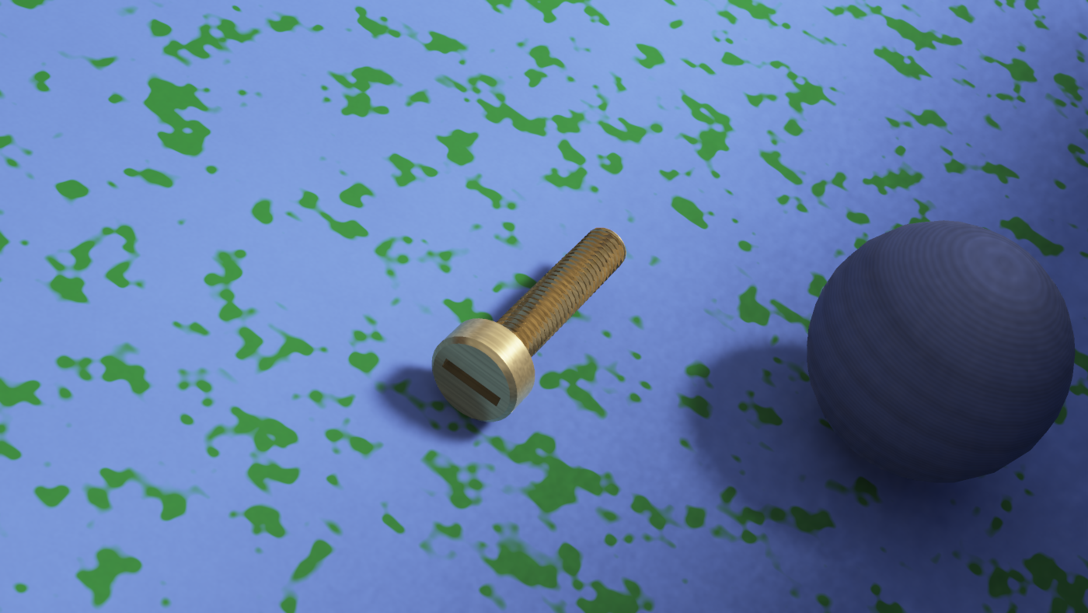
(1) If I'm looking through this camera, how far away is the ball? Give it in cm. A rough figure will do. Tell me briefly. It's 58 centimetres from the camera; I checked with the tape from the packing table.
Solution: You said it's 58 centimetres.
